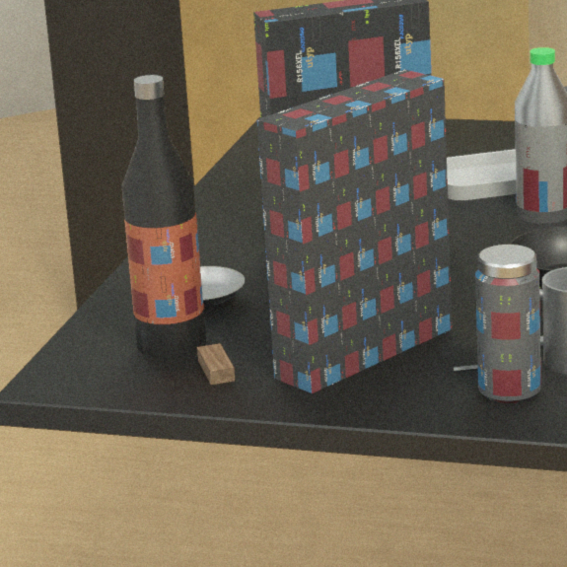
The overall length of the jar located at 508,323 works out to 0.16 metres.
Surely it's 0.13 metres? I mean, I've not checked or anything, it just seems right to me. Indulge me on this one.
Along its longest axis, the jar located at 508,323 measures 0.16 metres.
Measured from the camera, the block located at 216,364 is 2.16 metres away.
